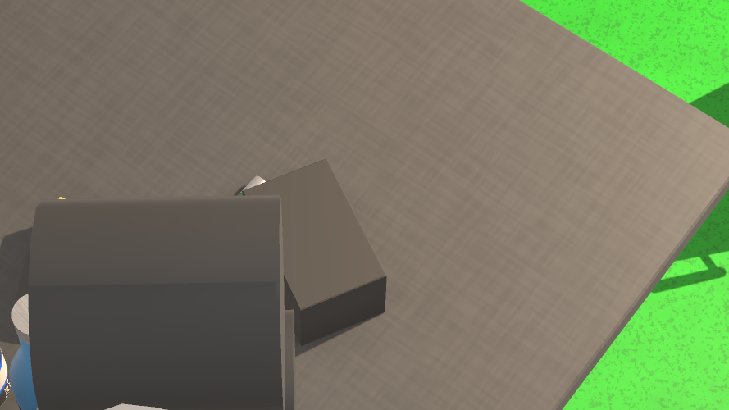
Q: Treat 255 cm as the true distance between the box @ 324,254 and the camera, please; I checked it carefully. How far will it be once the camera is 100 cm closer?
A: 155 cm
